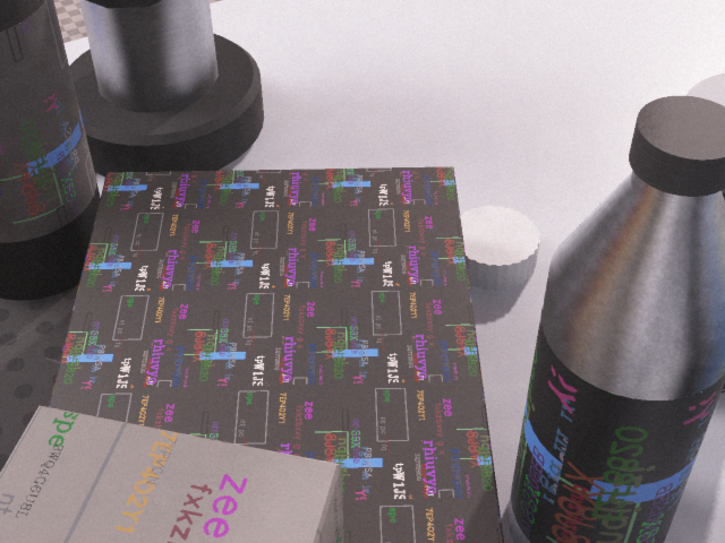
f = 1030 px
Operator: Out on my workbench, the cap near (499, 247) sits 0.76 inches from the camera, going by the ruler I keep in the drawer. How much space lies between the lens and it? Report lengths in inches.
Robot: That 0.76 inches doesn't fit this picture. I'd estimate 20.7 inches.
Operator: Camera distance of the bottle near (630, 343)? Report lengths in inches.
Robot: The camera is 12.2 inches from the bottle near (630, 343).
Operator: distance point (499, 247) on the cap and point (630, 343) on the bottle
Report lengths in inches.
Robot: 8.6 inches
